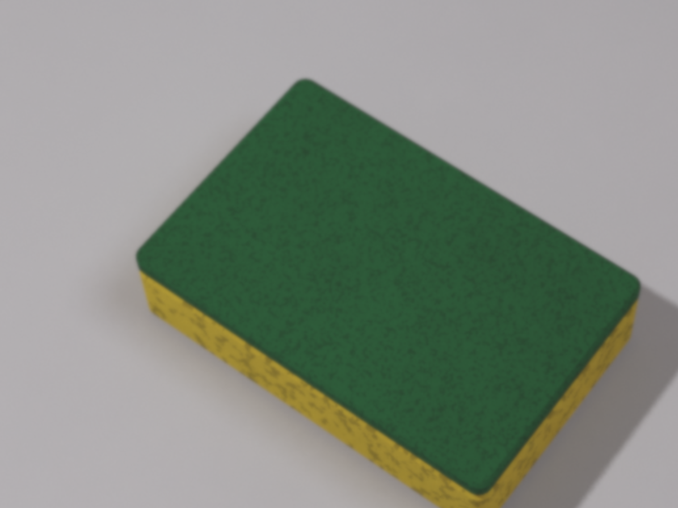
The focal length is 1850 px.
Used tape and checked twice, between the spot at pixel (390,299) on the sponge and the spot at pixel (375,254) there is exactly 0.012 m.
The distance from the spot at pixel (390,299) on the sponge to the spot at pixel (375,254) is 0.012 m.
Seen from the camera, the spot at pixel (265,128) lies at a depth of 0.434 m.
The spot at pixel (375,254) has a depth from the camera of 0.415 m.
